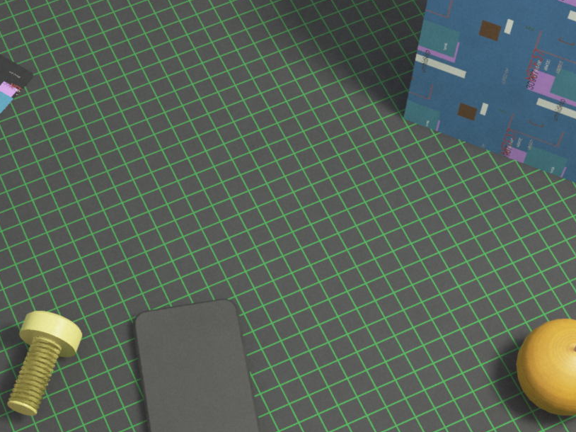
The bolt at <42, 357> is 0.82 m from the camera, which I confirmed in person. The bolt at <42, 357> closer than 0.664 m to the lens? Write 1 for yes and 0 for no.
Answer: 0
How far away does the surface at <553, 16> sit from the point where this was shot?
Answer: 0.789 m
